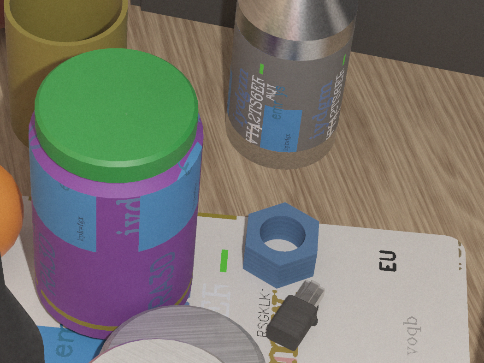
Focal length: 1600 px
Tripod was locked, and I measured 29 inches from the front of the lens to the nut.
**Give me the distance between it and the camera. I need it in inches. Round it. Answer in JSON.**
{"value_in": 29}

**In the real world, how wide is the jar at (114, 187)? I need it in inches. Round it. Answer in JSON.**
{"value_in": 3}

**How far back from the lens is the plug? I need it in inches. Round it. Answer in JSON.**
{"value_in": 28}

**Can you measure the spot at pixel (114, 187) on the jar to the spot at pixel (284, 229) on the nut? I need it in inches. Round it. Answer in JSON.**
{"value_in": 5}

